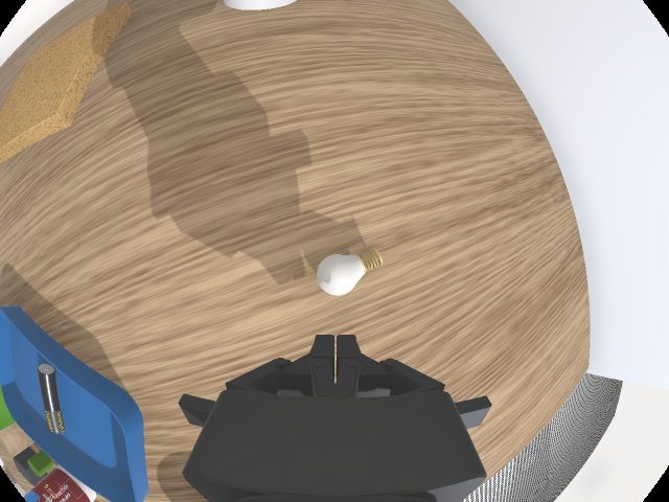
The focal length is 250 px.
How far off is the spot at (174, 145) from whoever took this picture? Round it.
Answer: about 5in
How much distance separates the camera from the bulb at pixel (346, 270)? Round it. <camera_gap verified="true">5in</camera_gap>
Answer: 5in
